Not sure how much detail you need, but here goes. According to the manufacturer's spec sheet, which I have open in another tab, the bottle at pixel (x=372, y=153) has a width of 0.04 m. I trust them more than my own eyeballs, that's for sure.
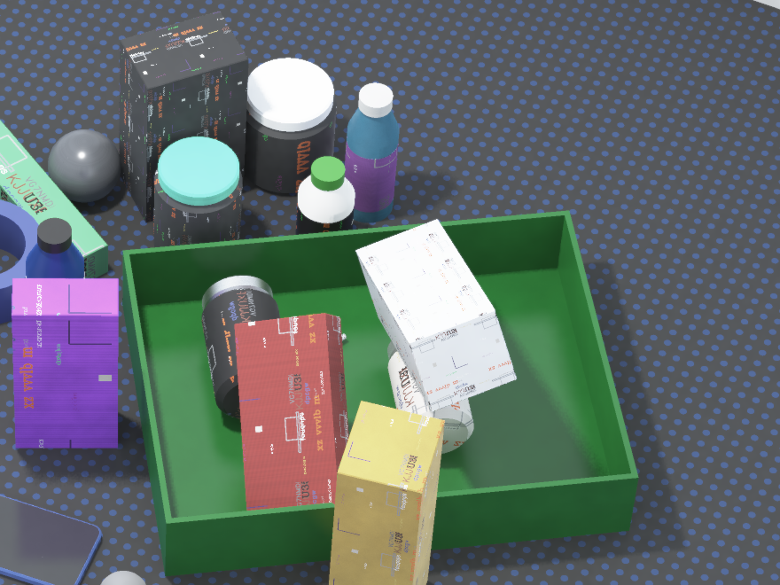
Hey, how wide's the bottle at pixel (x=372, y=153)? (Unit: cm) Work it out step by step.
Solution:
Physical size = 4.0 cm (as stated)
Answer: 4.0 cm
